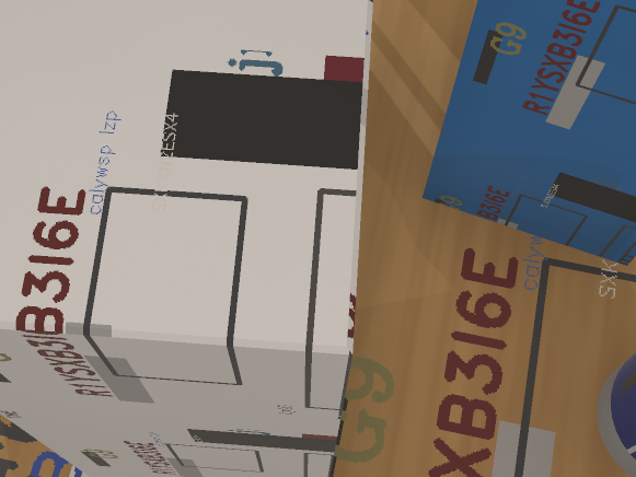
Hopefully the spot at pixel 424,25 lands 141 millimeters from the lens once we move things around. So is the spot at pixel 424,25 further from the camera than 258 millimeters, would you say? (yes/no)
yes
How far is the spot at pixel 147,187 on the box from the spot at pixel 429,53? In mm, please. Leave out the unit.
247
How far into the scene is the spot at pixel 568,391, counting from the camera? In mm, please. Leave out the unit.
315
